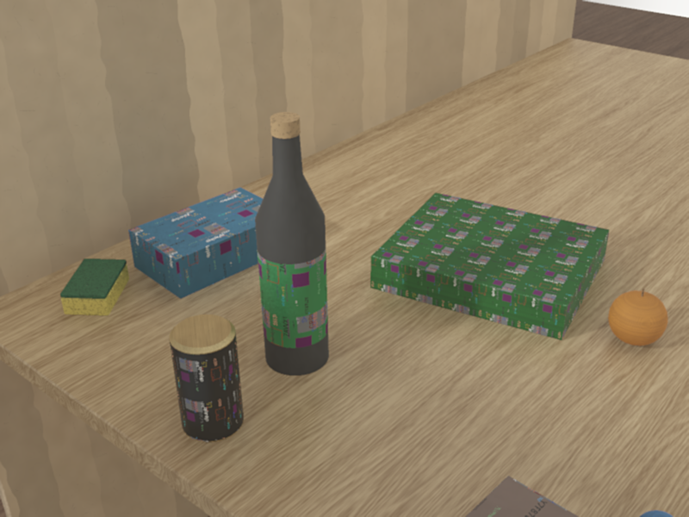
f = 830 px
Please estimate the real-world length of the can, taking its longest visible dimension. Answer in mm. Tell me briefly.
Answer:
The overall length of the can works out to 133 mm.
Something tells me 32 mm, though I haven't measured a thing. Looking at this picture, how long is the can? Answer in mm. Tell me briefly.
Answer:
The longest visible dimension of the can is 133 mm.
